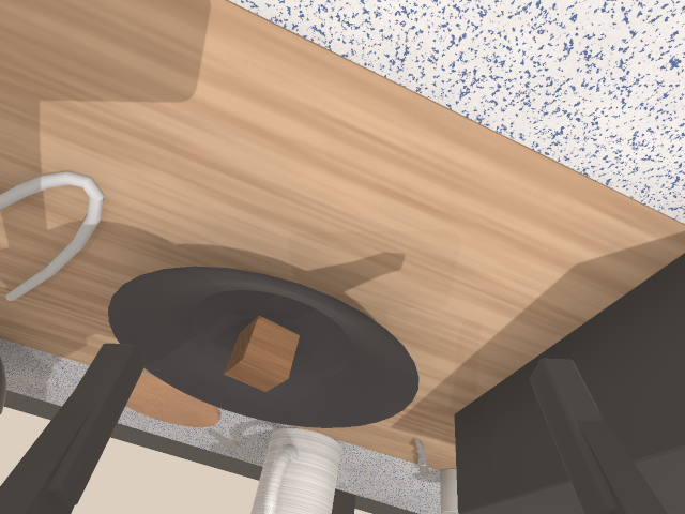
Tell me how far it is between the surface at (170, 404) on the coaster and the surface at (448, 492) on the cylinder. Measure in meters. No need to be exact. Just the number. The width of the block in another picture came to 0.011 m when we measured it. 0.27
